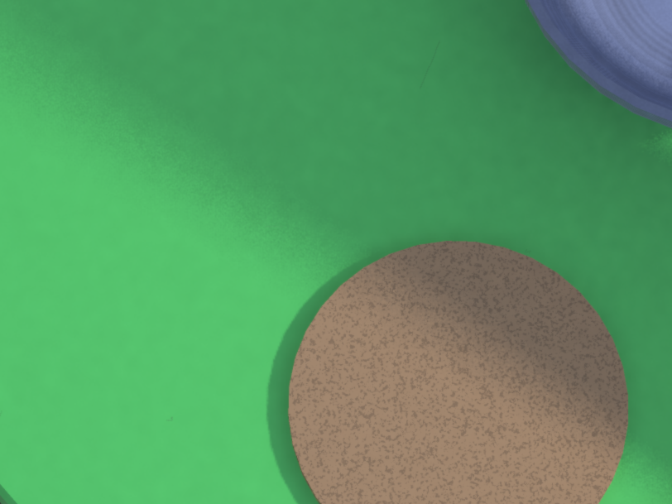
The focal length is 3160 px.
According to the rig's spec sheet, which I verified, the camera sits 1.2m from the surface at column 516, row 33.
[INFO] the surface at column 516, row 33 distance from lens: 1.2m.
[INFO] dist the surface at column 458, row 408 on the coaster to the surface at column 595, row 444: 0.05m.
